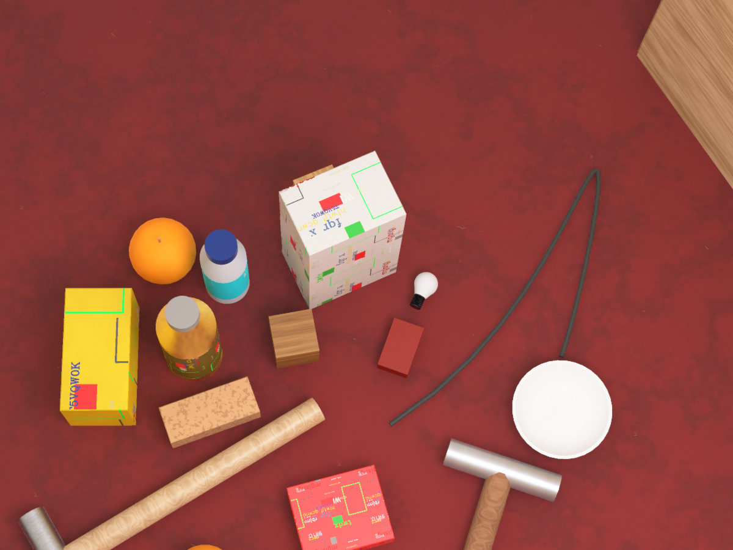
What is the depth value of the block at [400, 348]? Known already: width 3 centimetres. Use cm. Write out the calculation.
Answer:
True size ≈ 3.0 cm (given)
Endpoints: (385, 342), (415, 353)
Apparent size = sqrt((415 - 385)^2 + (353 - 342)^2) = 32 px
Focal length ≈ 1570 px
Depth = focal length * true size / apparent size = 1570 * 3.0 / 32 = 147.2 cm
